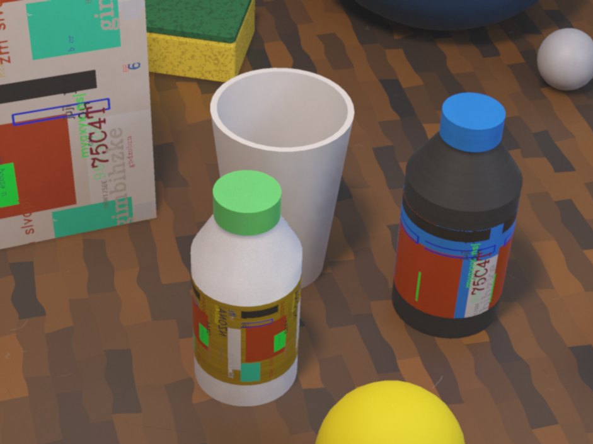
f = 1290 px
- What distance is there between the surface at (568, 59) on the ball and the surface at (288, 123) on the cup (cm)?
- About 22.8 cm.
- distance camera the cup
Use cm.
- About 67.8 cm.
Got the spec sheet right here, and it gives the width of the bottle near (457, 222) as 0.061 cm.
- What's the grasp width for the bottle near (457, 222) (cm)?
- I think there's been a mix-up: it looks like 5.6 cm, not 0.061 cm.
